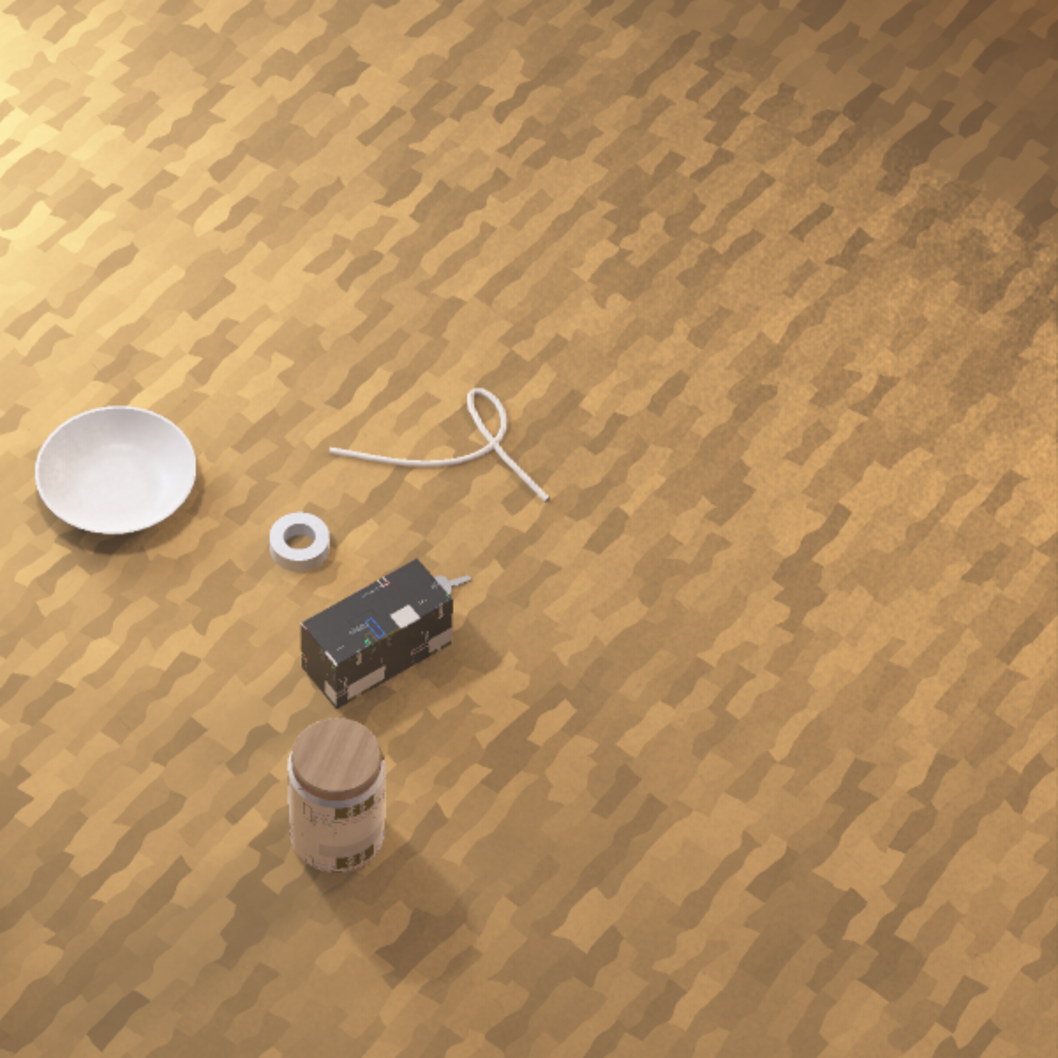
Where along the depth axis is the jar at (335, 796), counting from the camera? About 2.92 m.
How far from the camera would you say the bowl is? About 3.3 m.
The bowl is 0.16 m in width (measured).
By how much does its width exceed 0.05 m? 0.11 m.
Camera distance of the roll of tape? About 3.28 m.
